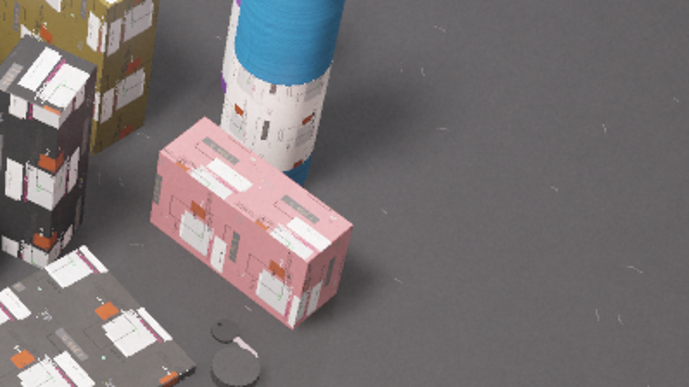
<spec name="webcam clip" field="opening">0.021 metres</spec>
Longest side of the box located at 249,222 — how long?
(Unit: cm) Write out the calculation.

Depth ≈ 205.6 cm
Endpoints: (160, 155), (336, 288)
Span in pixels = √((336 - 160)² + (288 - 155)²) = 221 px
Focal length ≈ 2320 px
Physical span = depth × span in pixels / focal length = 205.6 × 221 / 2320 = 19.6 cm
